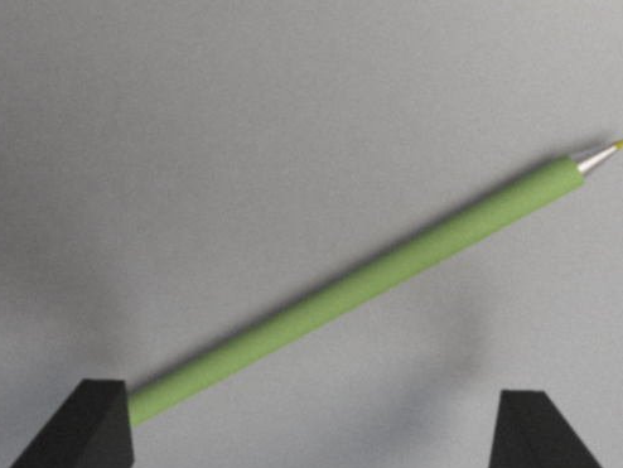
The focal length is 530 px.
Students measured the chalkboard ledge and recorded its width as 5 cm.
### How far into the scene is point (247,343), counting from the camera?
around 11.7 cm

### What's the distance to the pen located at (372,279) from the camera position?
around 11.1 cm

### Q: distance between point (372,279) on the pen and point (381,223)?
around 1.2 cm

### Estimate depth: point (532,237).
around 11.4 cm

